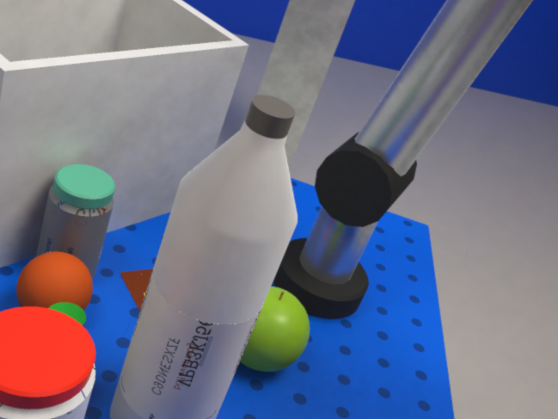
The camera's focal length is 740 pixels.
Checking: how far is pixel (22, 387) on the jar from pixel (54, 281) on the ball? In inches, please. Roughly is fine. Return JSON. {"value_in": 8}
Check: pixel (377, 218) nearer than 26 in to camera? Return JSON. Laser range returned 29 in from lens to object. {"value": false}
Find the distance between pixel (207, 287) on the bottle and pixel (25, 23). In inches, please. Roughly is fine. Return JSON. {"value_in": 18}
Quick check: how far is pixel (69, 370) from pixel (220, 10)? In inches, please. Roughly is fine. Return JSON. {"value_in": 114}
